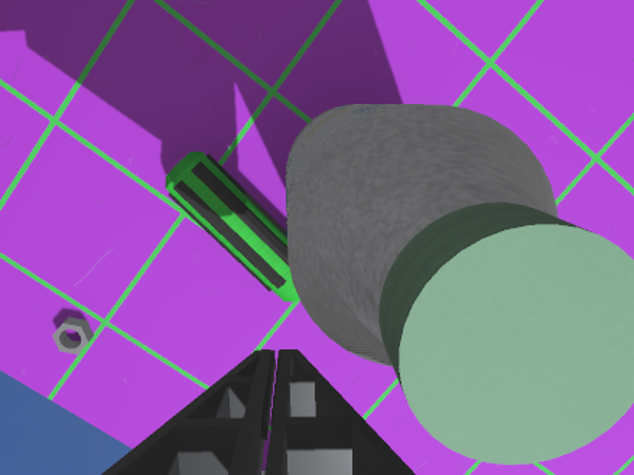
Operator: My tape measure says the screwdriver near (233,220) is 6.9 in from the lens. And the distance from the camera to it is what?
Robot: 6.9 in
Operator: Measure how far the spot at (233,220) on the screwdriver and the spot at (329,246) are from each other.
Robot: 3.9 in
